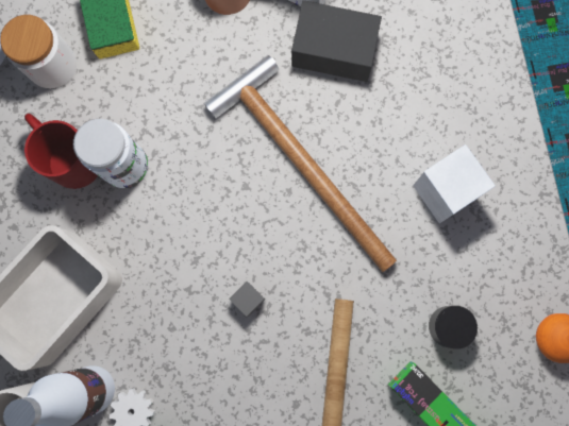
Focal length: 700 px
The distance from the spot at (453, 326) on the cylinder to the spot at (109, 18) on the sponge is 60cm.
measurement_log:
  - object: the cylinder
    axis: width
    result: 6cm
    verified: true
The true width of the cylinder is 6cm.
